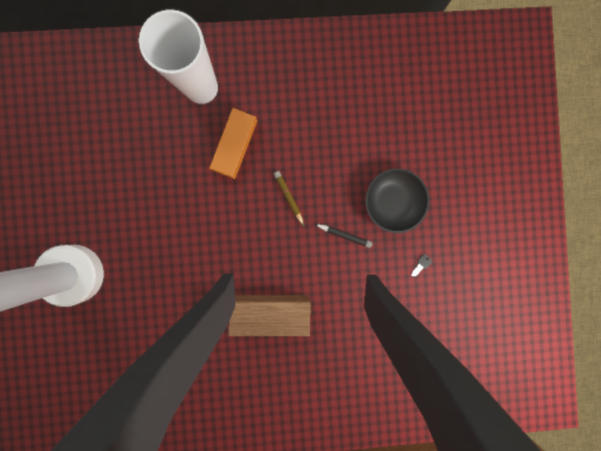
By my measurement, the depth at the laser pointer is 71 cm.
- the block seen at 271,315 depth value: 39 cm
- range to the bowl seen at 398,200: 43 cm
